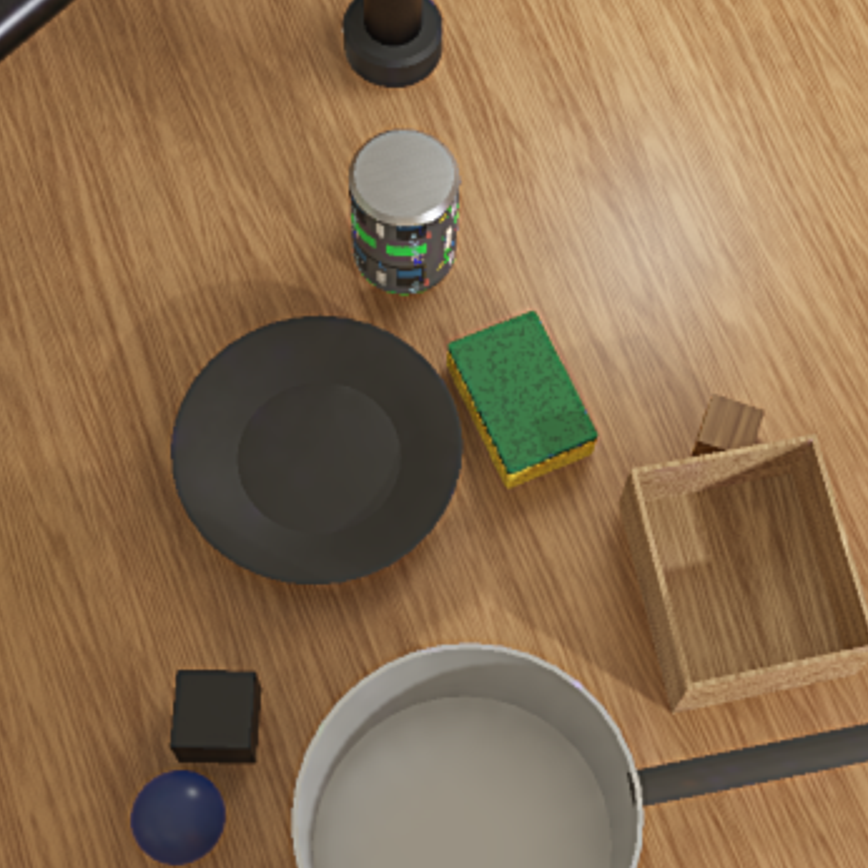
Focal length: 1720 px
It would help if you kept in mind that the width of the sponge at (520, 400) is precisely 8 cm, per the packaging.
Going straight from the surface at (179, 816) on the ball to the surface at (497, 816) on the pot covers 22 cm.
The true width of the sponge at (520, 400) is 8 cm.
